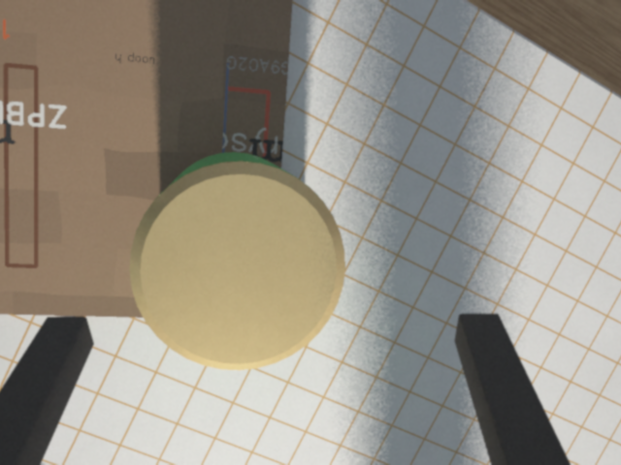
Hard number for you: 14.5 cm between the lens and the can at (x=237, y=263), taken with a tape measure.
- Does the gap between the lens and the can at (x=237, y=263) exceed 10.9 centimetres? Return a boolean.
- true
